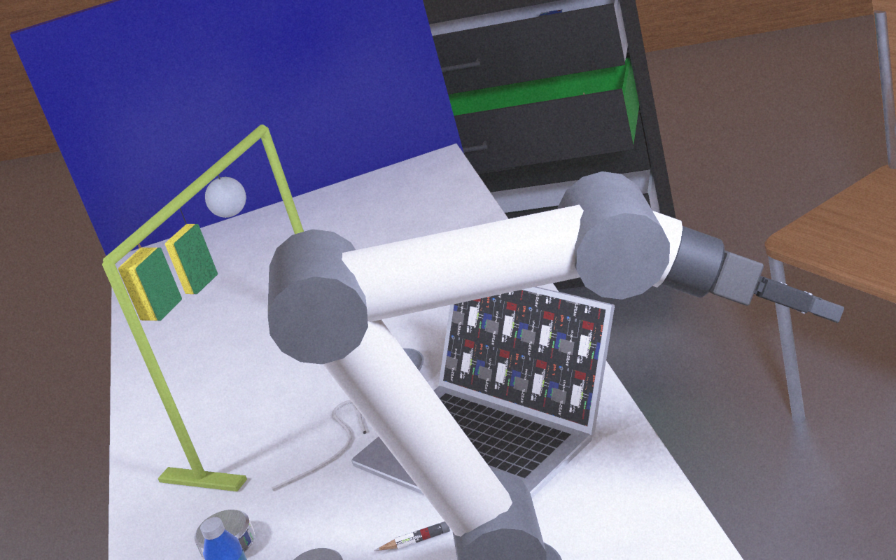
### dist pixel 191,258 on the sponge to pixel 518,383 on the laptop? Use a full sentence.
The Euclidean distance from pixel 191,258 on the sponge to pixel 518,383 on the laptop measures 0.55 metres.

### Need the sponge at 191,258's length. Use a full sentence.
The true length of the sponge at 191,258, not its pixel size, is 0.1 metres.

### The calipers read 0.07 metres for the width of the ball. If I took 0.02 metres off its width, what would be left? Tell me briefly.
It works out to 0.05 metres.

